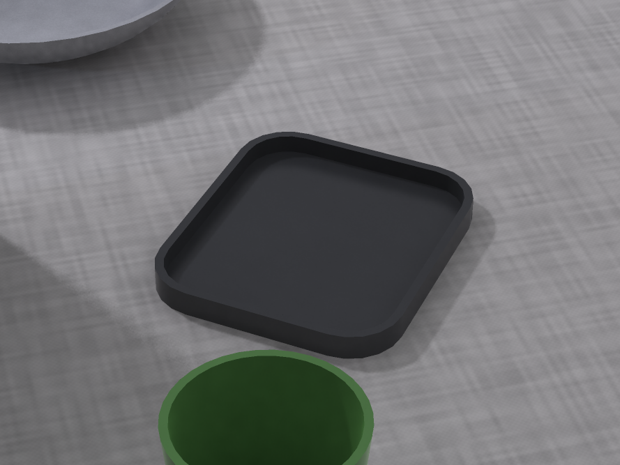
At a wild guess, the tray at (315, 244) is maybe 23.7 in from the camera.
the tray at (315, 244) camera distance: 33 in
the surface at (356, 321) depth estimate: 31.4 in
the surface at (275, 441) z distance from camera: 25.7 in
